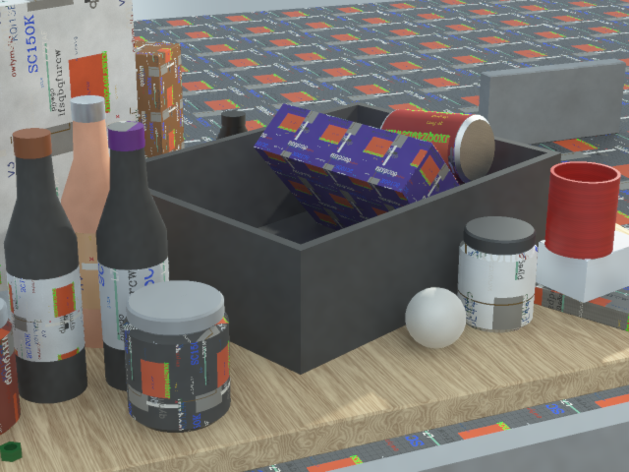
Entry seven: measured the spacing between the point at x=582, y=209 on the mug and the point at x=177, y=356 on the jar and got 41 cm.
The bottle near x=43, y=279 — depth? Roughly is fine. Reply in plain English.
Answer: The bottle near x=43, y=279 has a depth from the camera of 93 cm.
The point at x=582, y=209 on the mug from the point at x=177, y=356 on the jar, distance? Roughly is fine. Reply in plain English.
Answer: The vector from the point at x=582, y=209 on the mug to the point at x=177, y=356 on the jar has a length of 41 cm.
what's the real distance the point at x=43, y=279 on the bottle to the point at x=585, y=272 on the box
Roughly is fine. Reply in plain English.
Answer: A straight line from the point at x=43, y=279 on the bottle to the point at x=585, y=272 on the box would be 49 cm long.
